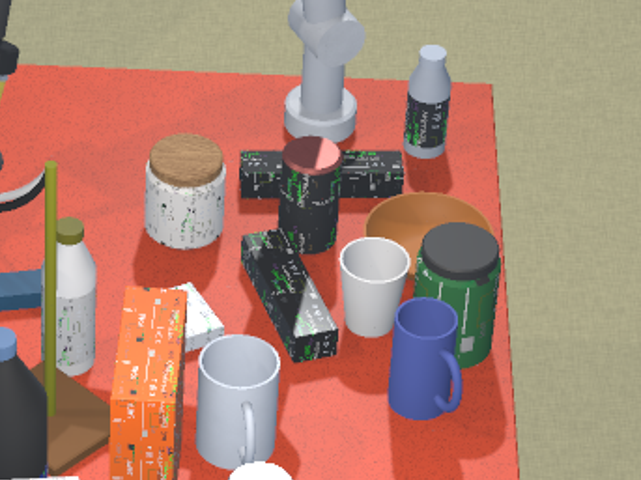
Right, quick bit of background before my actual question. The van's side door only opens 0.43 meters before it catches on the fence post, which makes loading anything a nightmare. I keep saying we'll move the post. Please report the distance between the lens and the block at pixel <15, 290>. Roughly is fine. roughly 3.6 meters
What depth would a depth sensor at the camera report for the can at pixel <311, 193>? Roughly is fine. roughly 3.6 meters
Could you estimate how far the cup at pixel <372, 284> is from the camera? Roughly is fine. roughly 3.5 meters
